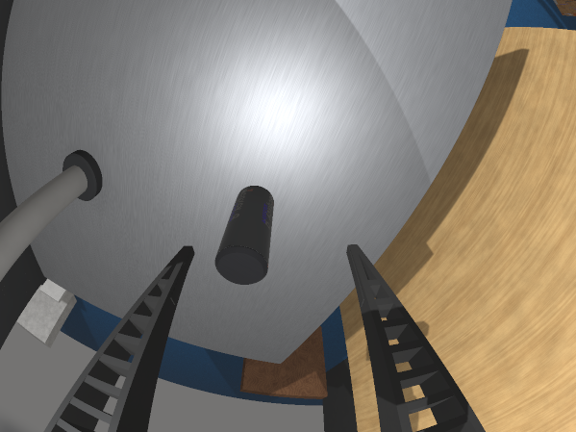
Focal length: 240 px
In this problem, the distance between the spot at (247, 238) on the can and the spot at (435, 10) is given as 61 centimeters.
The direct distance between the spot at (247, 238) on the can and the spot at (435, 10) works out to 61 centimeters.
